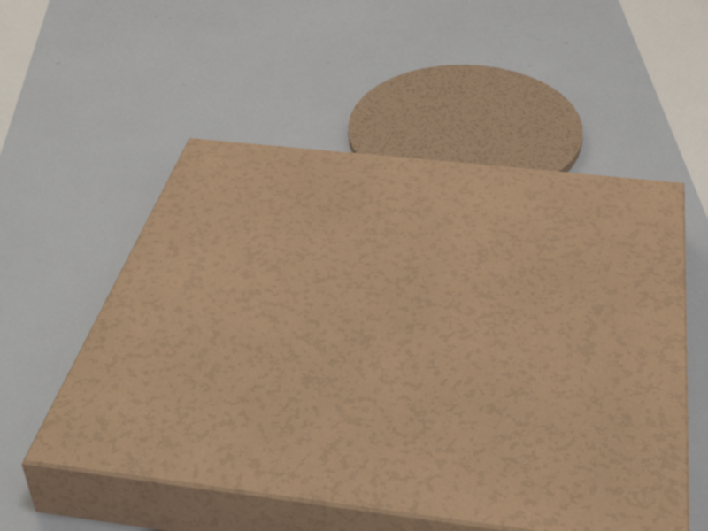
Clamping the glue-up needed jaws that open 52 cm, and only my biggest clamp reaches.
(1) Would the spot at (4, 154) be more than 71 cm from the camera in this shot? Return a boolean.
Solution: false
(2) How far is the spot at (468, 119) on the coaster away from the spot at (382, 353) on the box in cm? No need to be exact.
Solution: The direct distance between the spot at (468, 119) on the coaster and the spot at (382, 353) on the box works out to 15 cm.
